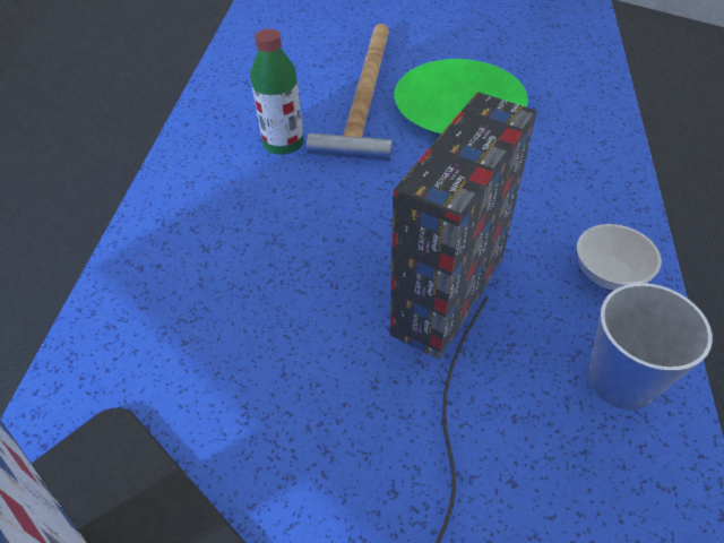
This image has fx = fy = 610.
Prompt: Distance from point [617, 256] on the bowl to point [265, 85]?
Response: 0.455 meters

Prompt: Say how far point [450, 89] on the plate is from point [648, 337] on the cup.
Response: 0.48 meters

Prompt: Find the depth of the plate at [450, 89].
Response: 0.898 meters

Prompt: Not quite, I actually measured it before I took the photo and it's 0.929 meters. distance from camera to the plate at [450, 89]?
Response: 0.929 meters

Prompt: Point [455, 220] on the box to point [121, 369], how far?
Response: 0.383 meters

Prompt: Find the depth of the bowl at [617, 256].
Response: 0.707 meters

